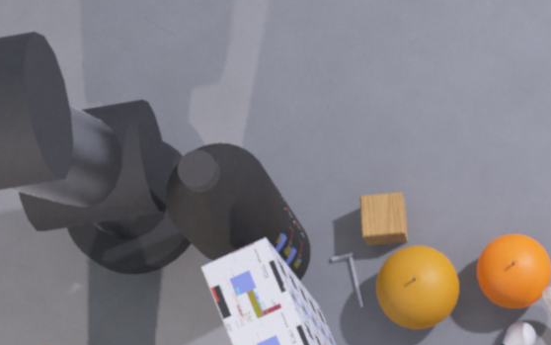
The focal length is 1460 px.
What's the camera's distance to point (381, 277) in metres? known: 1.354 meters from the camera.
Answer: 1.354 meters
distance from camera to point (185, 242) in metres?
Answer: About 1.434 meters
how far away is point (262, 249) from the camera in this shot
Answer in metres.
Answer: About 1.13 meters
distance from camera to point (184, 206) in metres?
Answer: About 1.186 meters
